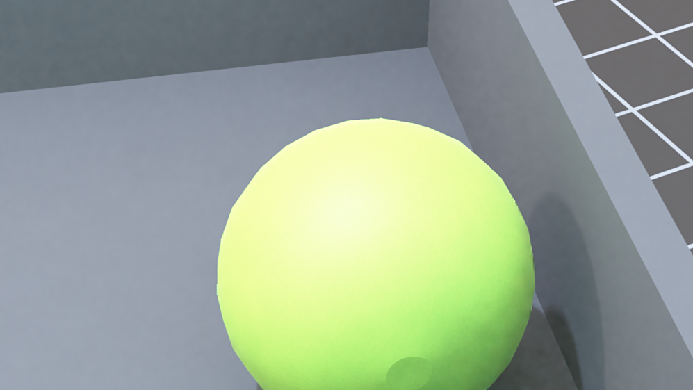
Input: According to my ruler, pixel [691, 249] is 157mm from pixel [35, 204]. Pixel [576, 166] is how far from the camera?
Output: 388mm
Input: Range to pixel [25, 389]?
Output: 407mm
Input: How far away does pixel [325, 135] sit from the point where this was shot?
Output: 376mm
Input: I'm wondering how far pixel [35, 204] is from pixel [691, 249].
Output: 157mm
